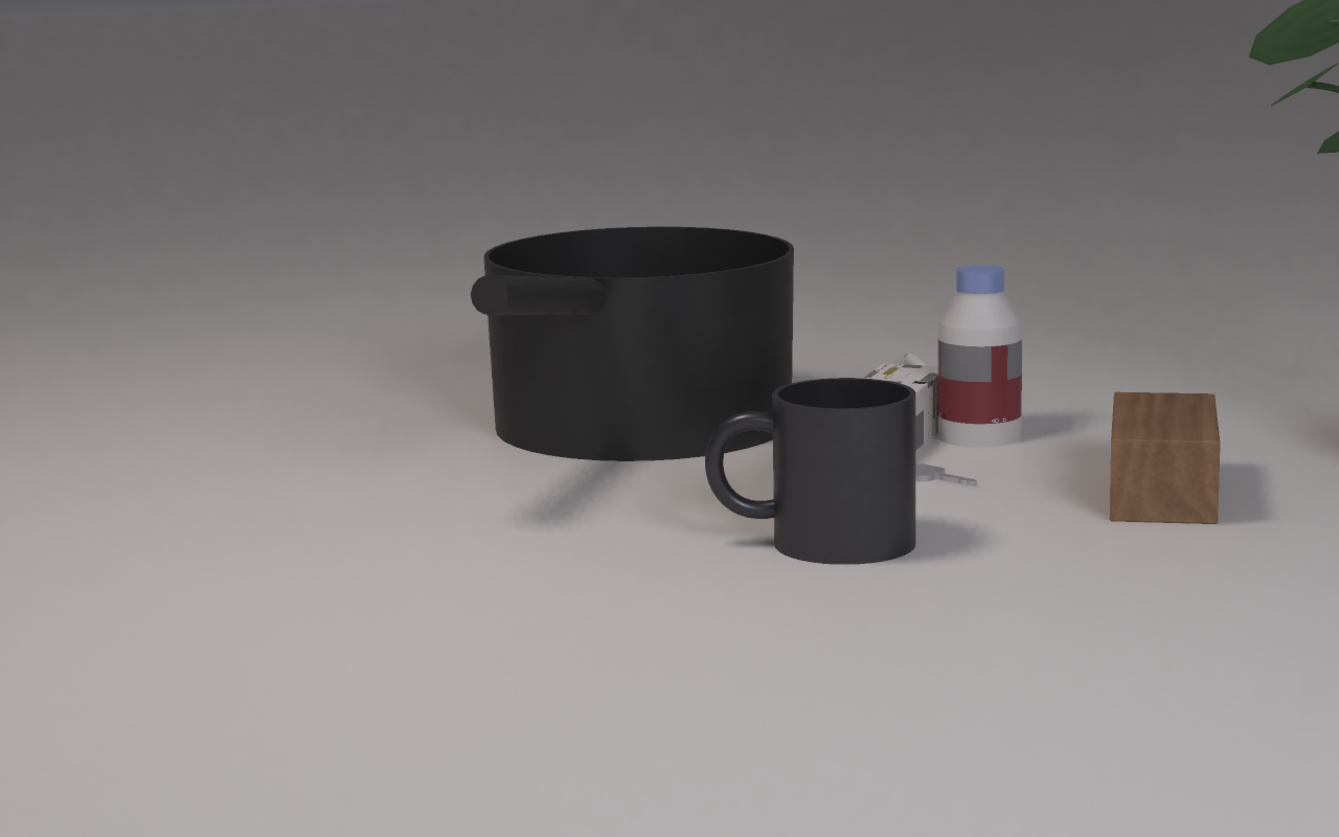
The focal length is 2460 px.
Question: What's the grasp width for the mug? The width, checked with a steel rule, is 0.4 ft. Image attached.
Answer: 0.4 ft

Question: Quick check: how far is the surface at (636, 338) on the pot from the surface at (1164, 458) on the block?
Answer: 1.2 ft

